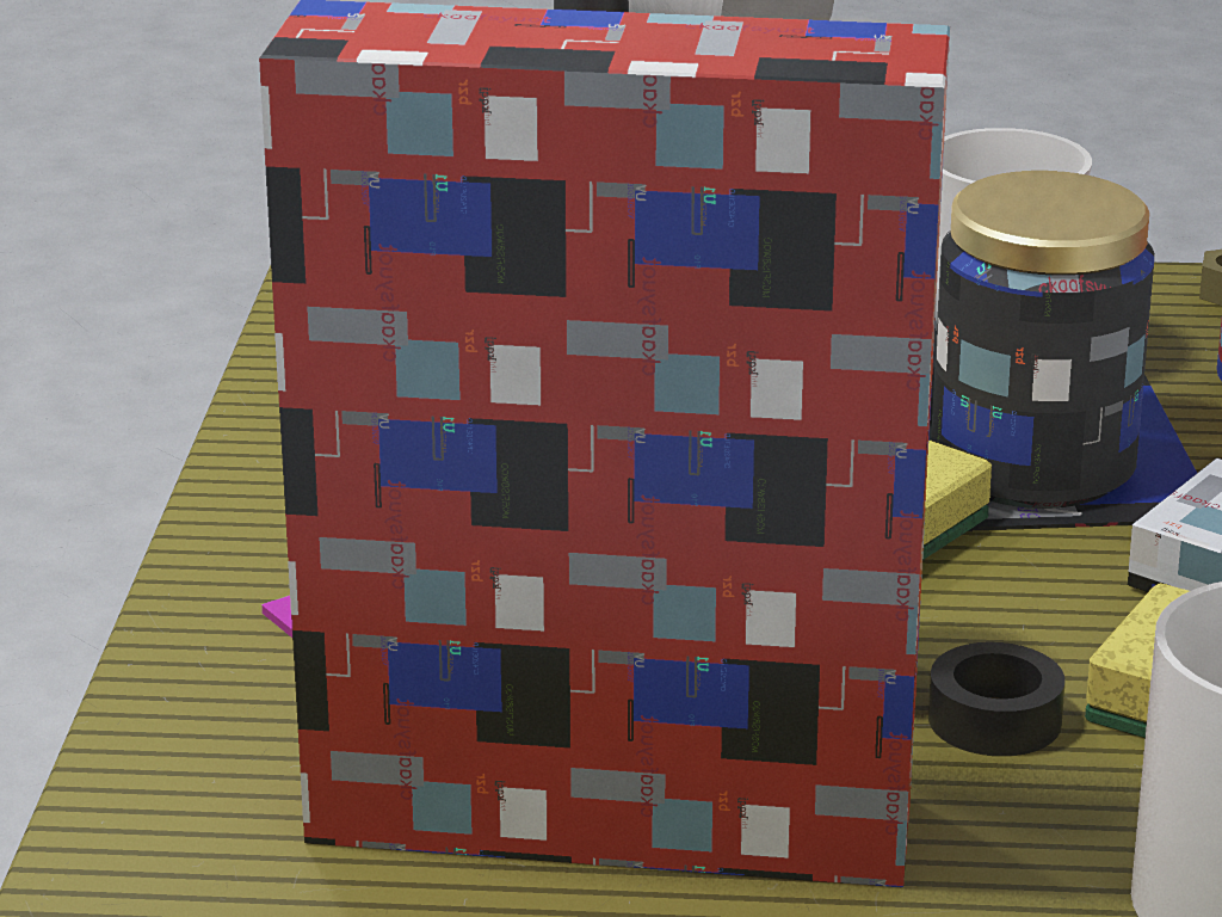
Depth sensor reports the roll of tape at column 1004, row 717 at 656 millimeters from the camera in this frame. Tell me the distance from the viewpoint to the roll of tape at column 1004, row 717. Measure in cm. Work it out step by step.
Distance = 65.6 cm (as stated)
No estimate is needed, so the answer is 65.6 cm.
